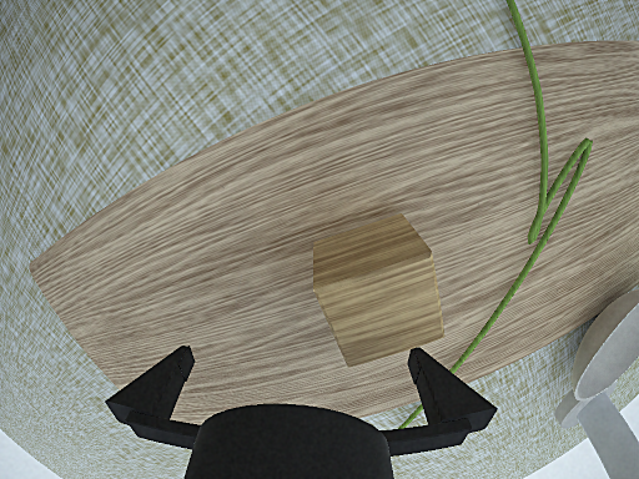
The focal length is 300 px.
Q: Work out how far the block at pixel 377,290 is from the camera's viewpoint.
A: ~0.1 m
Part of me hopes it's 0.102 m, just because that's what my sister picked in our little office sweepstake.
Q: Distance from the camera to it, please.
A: ~0.1 m
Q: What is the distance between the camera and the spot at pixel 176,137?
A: ~0.12 m
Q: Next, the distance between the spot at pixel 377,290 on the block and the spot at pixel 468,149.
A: ~0.08 m
